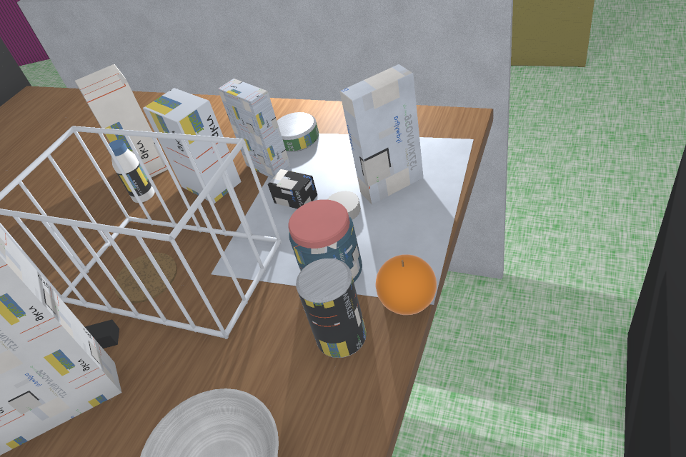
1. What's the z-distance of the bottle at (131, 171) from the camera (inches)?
38.2in or so.
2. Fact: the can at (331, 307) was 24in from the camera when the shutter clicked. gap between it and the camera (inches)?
Depth: 24in.
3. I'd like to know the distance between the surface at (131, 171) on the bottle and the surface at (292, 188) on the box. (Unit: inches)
11.2in
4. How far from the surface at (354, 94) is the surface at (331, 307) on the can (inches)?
I get 11.8in.
